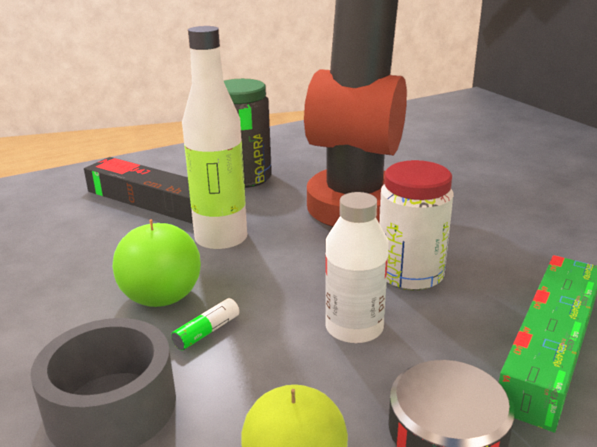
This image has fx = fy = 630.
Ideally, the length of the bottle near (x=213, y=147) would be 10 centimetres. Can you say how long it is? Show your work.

Depth ≈ 64.9 cm
Edges: (204, 26), (220, 248)
Span in the image = √((220 - 204)² + (248 - 26)²) = 223 px
Actual span = depth × span in the image / focal length = 64.9 × 223 / 630 = 23.0 cm
